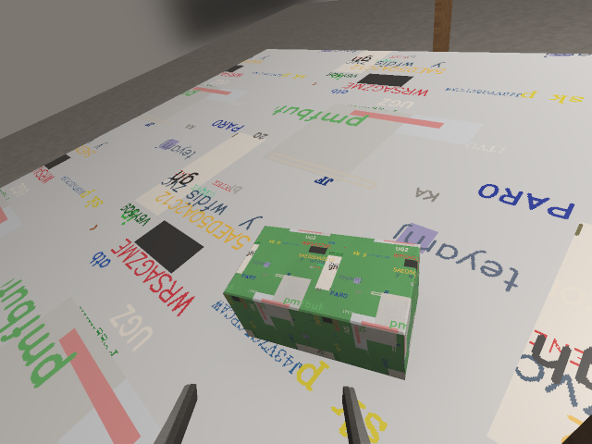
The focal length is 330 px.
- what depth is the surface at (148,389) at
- 0.196 m
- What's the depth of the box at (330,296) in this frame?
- 0.161 m
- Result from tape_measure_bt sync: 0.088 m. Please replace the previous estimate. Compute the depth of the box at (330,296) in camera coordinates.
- 0.088 m
